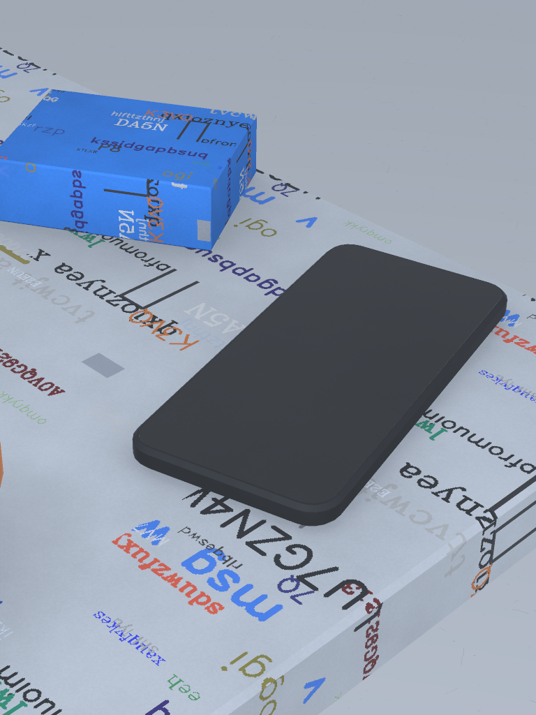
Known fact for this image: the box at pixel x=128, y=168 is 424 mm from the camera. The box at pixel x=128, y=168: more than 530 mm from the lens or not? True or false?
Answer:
False.
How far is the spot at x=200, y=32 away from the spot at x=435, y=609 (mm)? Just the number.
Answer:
1742
